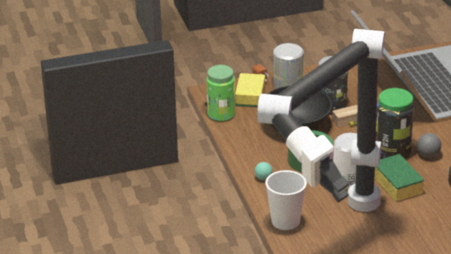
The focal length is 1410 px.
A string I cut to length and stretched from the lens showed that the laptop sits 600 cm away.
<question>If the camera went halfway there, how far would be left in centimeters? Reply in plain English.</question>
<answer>That comes to 300 cm.</answer>
